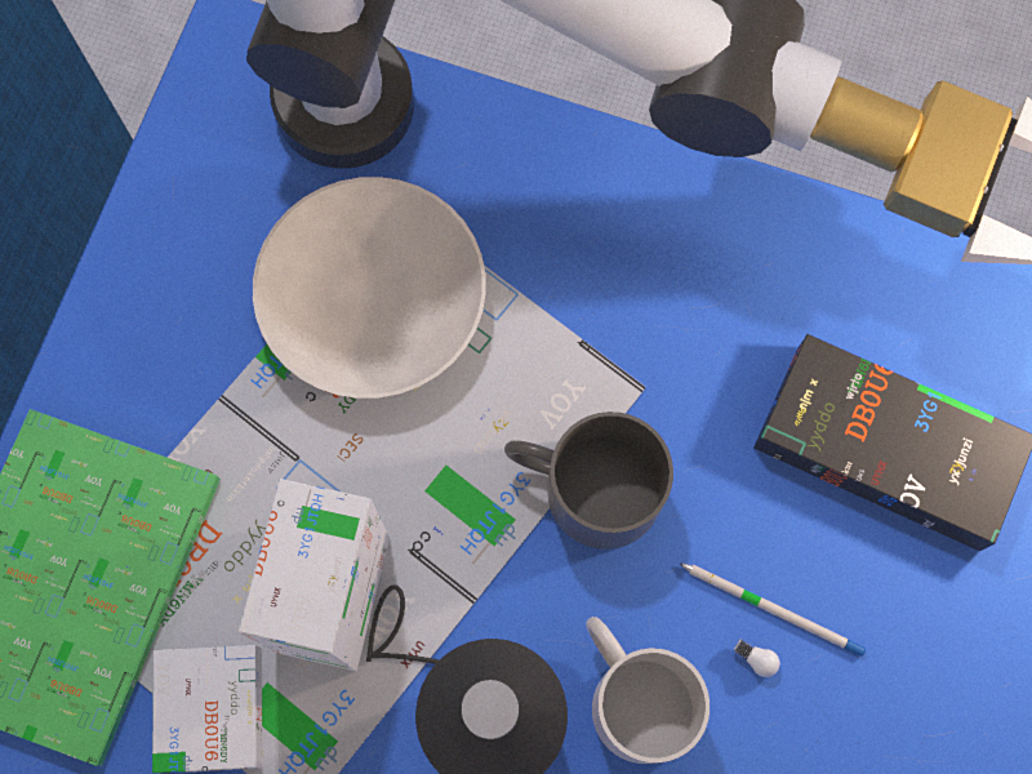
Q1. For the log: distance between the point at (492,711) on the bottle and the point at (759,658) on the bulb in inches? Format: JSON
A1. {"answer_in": 13.9}

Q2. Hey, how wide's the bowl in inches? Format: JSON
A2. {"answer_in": 6.9}

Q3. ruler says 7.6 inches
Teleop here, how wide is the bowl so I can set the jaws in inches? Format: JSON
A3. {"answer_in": 7.6}

